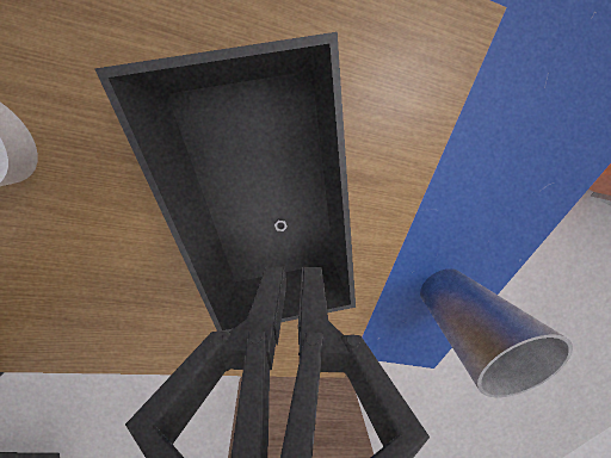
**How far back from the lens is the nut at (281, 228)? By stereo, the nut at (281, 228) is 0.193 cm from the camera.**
That 0.193 cm doesn't fit this picture. I'd estimate 0.193m.

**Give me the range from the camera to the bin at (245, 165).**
roughly 0.171m

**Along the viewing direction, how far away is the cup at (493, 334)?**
roughly 0.168m

